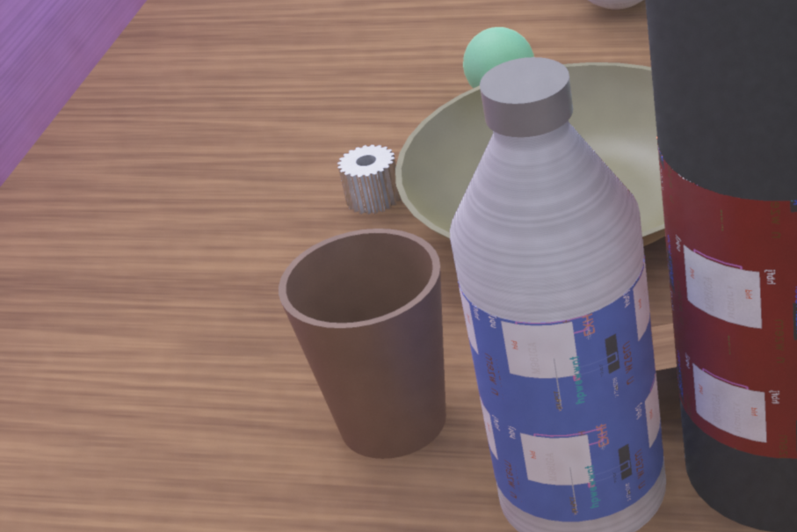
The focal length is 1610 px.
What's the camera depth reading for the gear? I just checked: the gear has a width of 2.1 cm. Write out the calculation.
Real size = 2.1 cm (given)
Endpoints: (343, 186), (394, 174)
Apparent size = sqrt((394 - 343)^2 + (186 - 174)^2) = 52 px
Depth = focal length * real size / apparent size = 1610 * 2.1 / 52 = 65.0 cm
